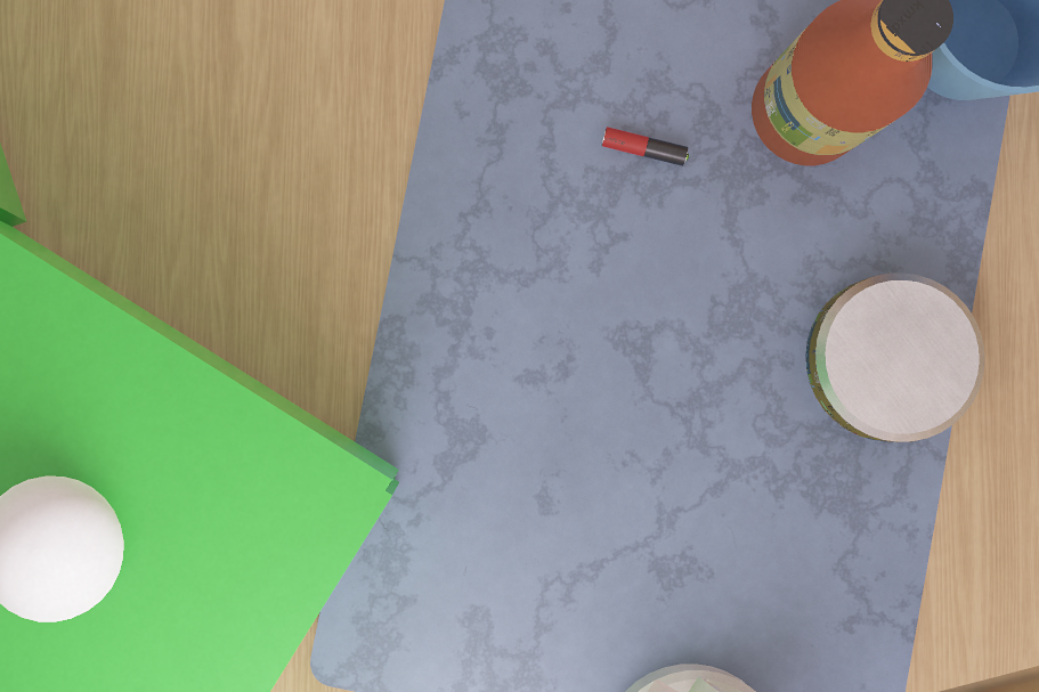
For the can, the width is 8.8cm.
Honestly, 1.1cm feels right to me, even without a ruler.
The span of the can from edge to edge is 8.8cm.
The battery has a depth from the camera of 102.9cm.
